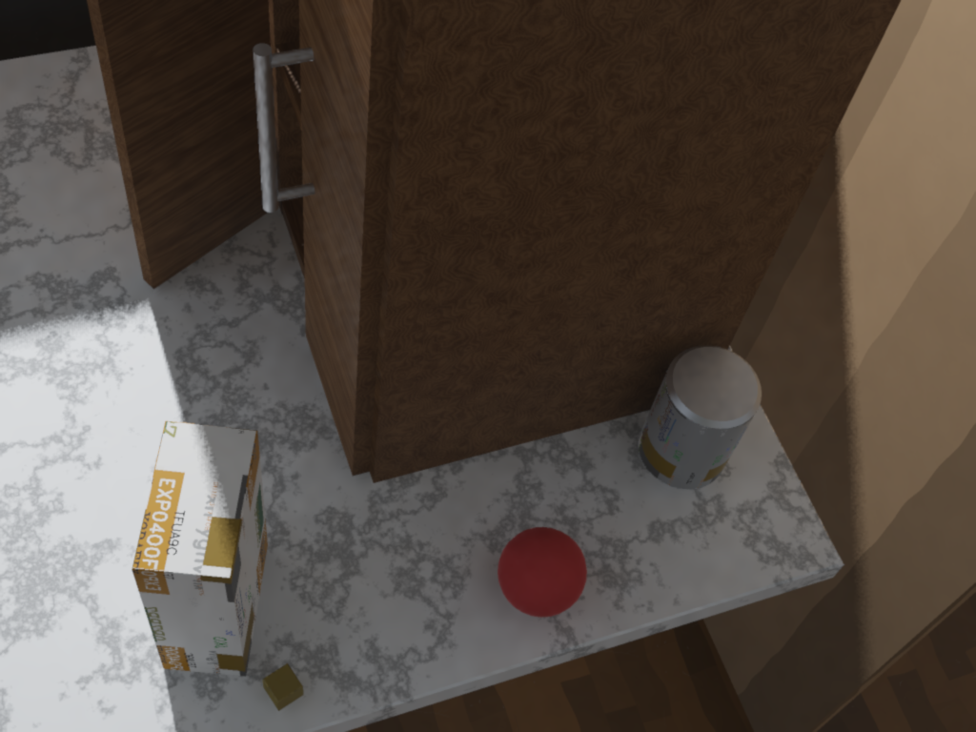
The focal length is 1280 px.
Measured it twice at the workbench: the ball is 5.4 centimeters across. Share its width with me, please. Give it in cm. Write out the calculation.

Physical span = 5.4 cm, as given
So the width is 5.4 cm.
